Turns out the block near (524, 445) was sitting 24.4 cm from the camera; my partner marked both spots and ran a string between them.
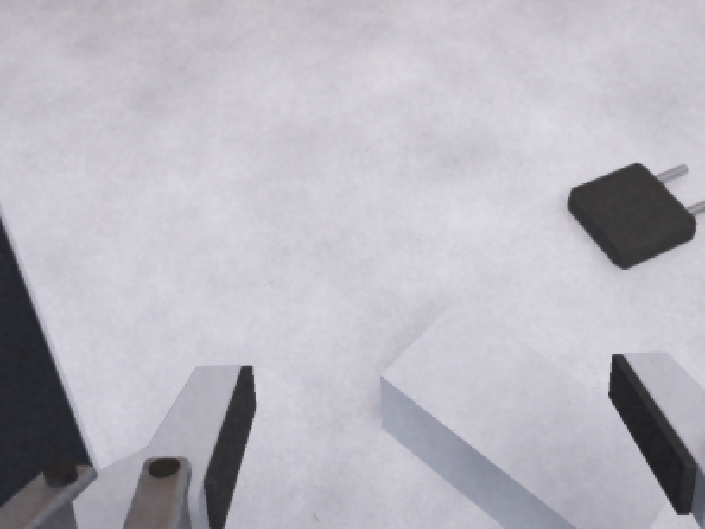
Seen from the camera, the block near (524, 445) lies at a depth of 24.4 cm.
